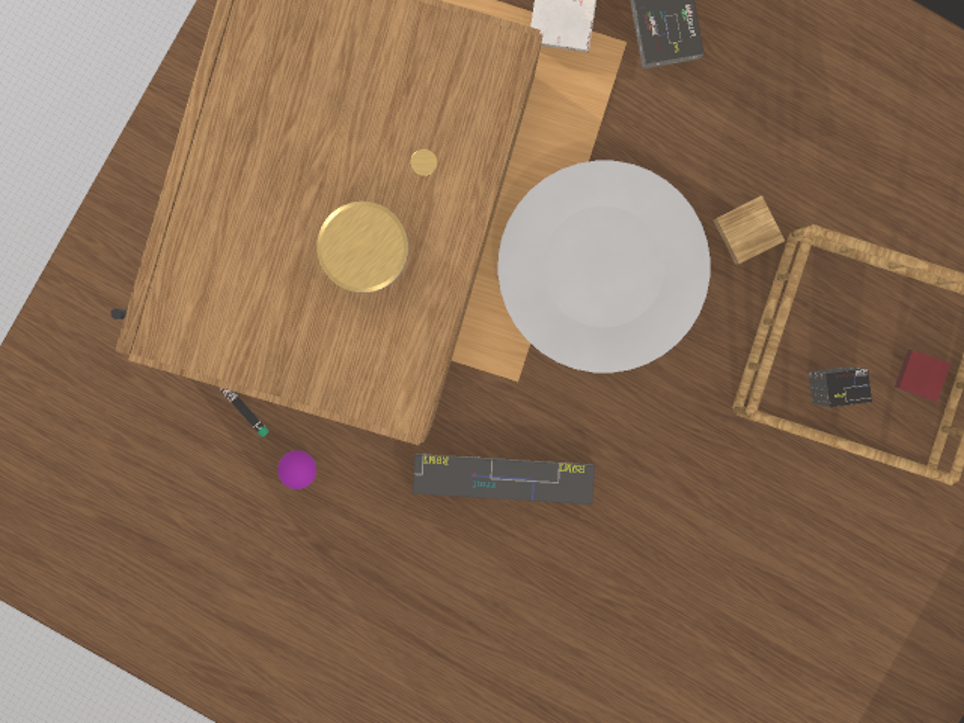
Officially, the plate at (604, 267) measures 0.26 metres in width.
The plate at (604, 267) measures 0.26 metres across.
